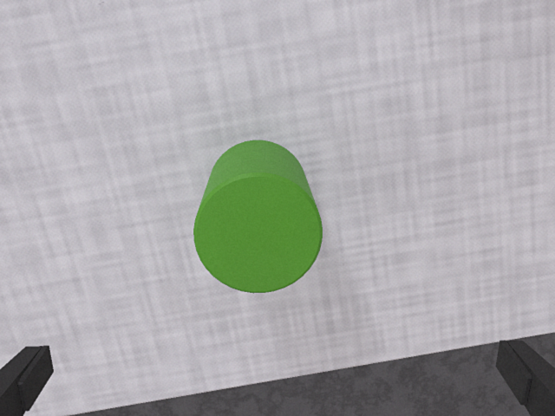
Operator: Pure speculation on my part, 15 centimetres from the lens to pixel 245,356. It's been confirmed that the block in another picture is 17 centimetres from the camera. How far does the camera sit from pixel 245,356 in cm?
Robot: Maybe 24 centimetres.
